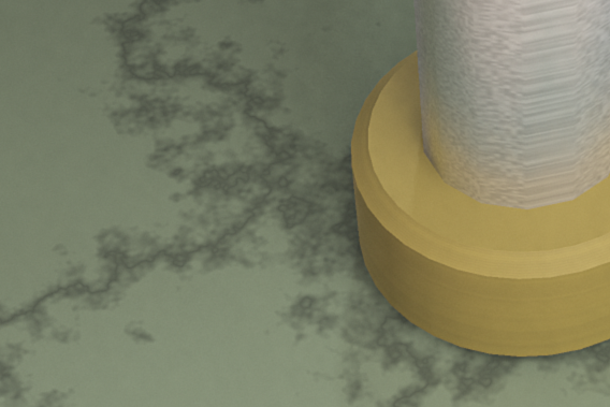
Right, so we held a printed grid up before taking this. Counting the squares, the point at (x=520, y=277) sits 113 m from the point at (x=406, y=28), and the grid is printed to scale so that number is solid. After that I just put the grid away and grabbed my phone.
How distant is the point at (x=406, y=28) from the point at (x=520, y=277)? That 113 m doesn't fit this picture. I'd estimate 113 mm.
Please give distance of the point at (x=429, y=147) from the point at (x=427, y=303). About 34 mm
